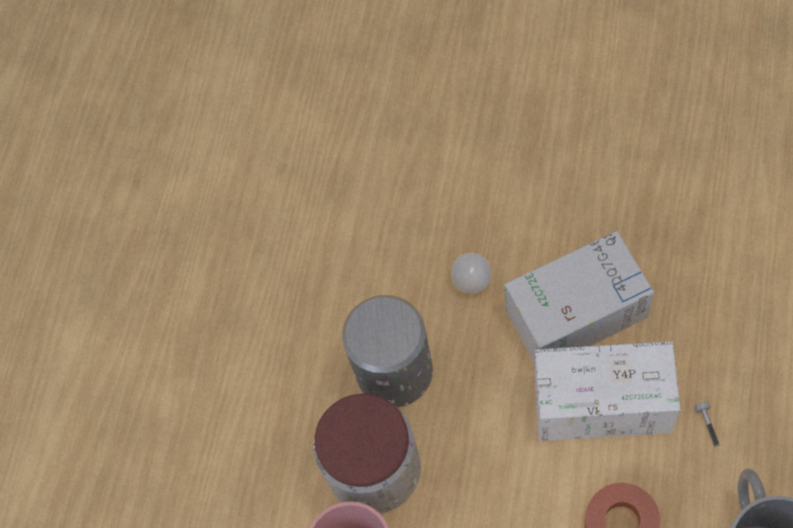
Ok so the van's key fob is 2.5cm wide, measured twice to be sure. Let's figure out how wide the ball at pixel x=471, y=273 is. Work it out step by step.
Distance ≈ 122.5 cm
Edges: (451, 273), (490, 273)
Apparent size = 490 - 451 = 39 px
Focal length ≈ 1270 px
True size = distance × apparent size / focal length = 122.5 × 39 / 1270 = 3.8 cm
